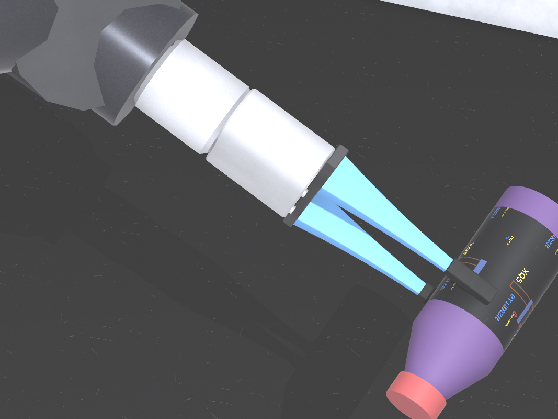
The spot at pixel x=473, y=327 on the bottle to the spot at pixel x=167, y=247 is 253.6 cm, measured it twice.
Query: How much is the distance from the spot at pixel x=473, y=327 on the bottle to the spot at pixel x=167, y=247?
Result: 253.6 cm
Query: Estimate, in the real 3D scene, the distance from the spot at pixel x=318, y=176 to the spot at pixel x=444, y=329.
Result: 11.9 cm
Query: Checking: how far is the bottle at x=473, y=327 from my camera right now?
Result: 125 cm
